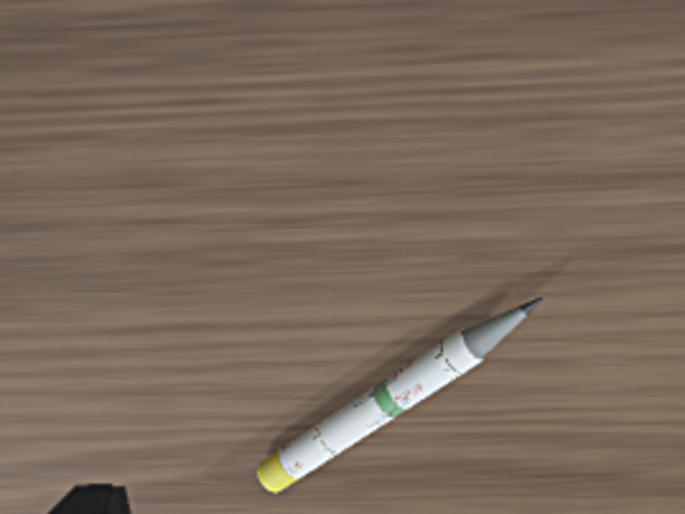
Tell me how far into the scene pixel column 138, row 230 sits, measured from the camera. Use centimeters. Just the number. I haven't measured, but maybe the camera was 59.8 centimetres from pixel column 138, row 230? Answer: 31.7
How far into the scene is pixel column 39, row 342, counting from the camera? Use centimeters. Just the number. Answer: 34.3
